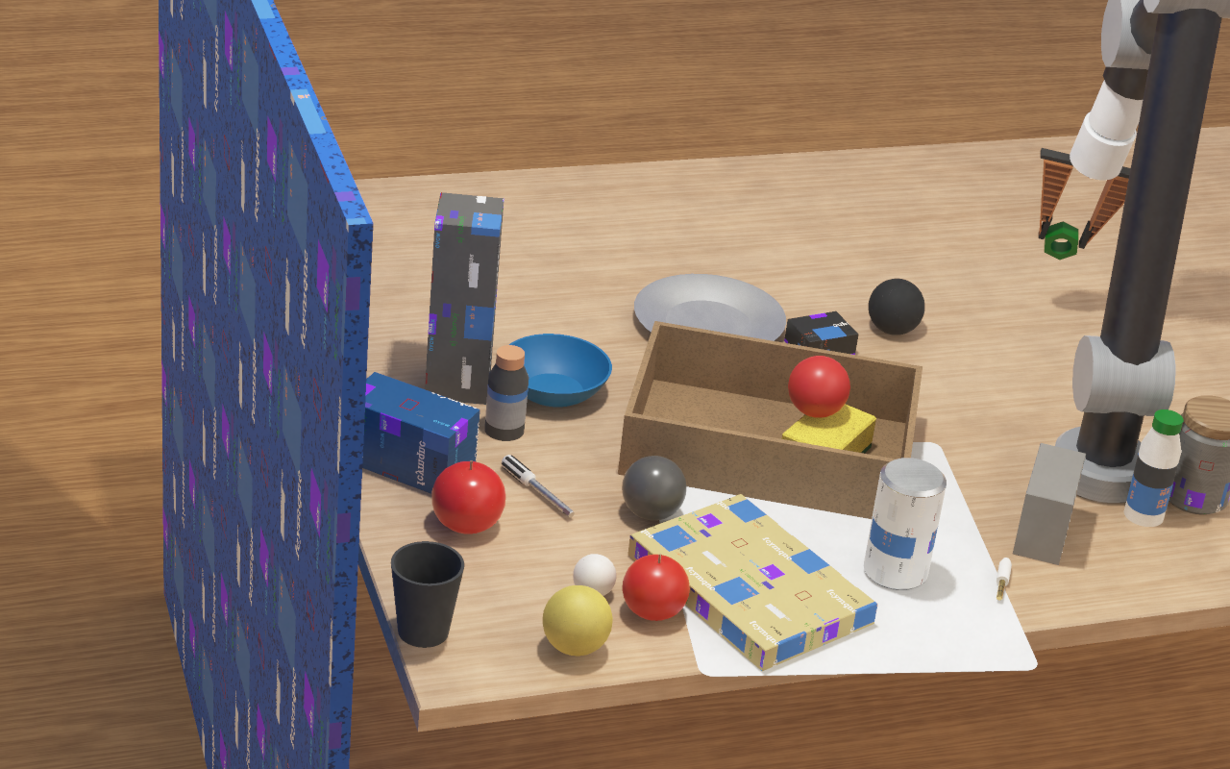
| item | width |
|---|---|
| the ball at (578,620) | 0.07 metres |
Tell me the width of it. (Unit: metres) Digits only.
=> 0.07
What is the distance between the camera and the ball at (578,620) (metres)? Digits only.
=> 2.4
